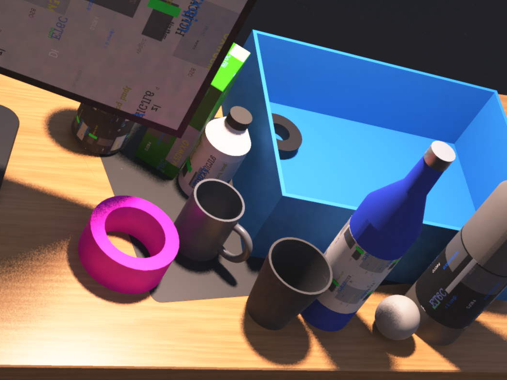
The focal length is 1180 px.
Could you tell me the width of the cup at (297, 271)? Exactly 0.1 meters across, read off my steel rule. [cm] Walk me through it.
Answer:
Actual size = 10.0 cm (from the question)
There's nothing to calculate: the width is 10.0 cm.
